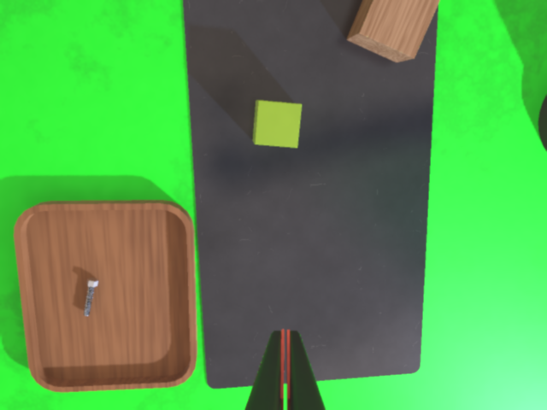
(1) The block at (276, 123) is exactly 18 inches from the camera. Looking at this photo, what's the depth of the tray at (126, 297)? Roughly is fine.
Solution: 21 inches
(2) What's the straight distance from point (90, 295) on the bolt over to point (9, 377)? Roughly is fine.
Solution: 6 inches
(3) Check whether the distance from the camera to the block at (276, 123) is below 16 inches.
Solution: no
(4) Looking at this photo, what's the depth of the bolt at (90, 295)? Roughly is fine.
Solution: 20 inches
